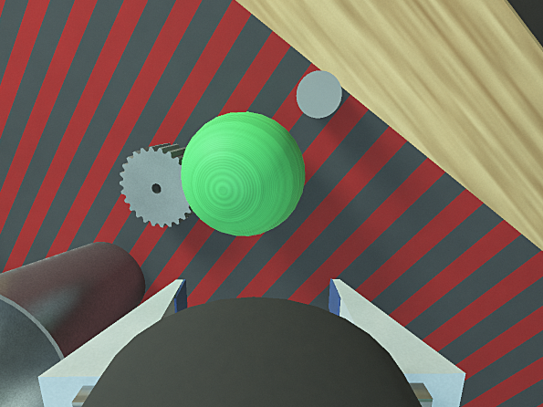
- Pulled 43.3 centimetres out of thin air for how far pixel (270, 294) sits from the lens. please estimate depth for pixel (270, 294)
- 23.1 centimetres or so.
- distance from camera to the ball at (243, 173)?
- It's about 14 centimetres away.
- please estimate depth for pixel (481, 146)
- Roughly 17.7 centimetres from the viewpoint.
